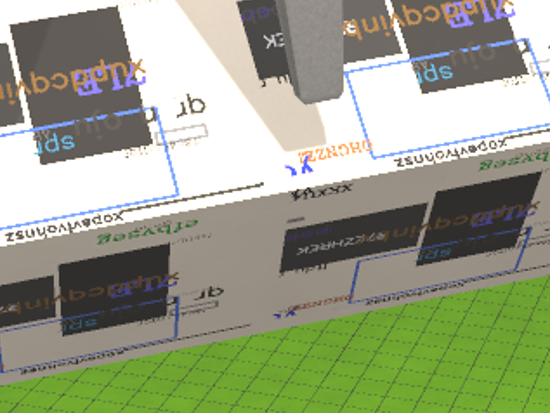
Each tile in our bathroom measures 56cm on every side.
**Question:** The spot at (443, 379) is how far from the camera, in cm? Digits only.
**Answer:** 259.9

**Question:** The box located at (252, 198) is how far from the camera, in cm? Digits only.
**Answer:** 46.4

